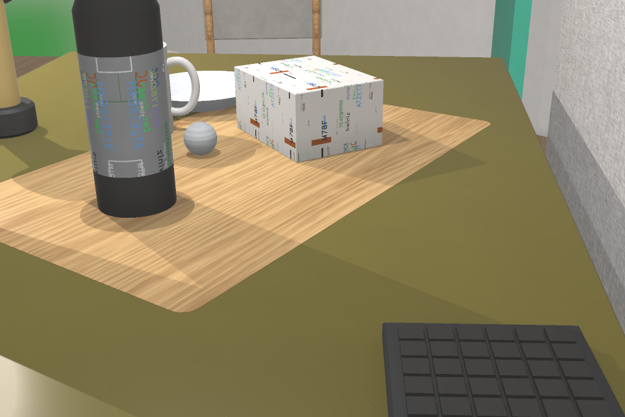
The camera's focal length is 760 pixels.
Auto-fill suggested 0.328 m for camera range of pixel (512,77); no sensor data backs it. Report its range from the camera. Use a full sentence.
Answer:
The range from the camera to pixel (512,77) is 3.085 m.
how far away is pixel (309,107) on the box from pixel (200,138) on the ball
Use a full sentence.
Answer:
The vector from pixel (200,138) on the ball to pixel (309,107) on the box has a length of 0.127 m.
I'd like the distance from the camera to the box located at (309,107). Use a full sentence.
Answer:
The box located at (309,107) has a depth from the camera of 0.828 m.
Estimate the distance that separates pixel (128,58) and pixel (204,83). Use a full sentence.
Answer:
Measured point to point, pixel (128,58) and pixel (204,83) are 0.483 m apart.
